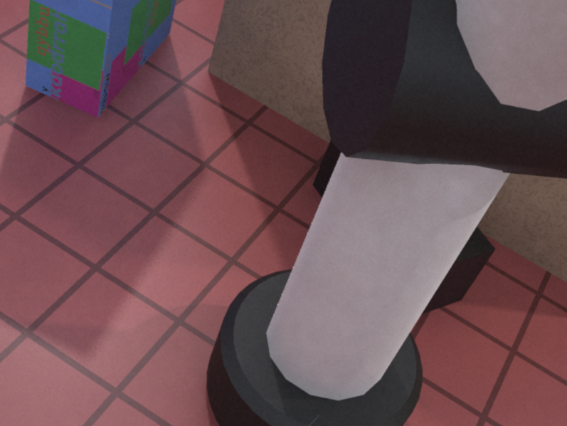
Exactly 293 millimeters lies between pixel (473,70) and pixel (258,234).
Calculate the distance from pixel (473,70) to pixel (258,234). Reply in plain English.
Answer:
I'll go with the given 293 millimeters.
